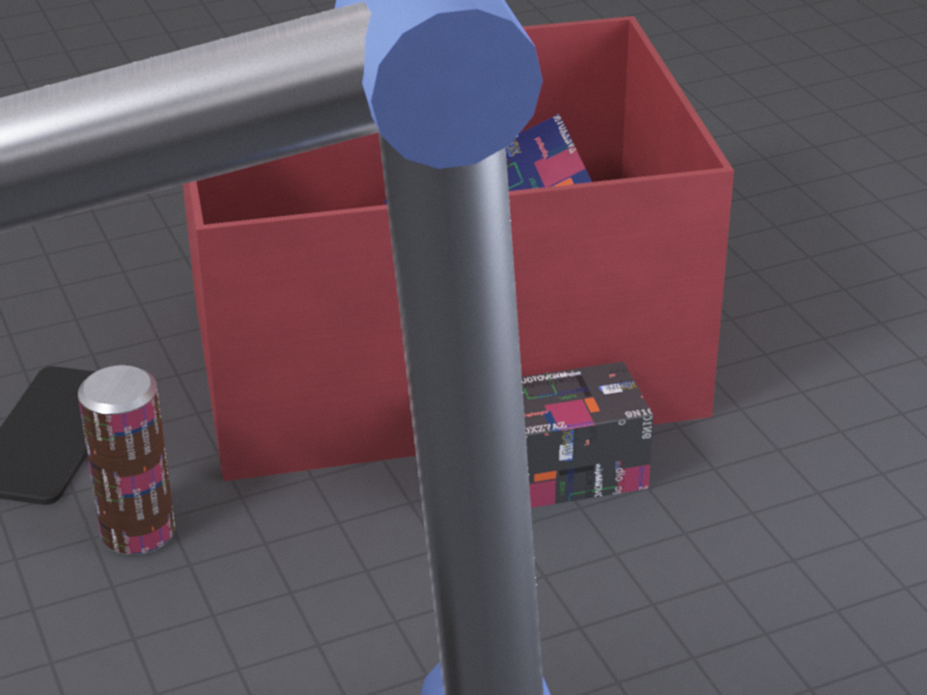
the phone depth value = 1.4 m
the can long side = 0.14 m
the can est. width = 0.05 m
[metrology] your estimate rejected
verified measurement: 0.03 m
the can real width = 0.03 m
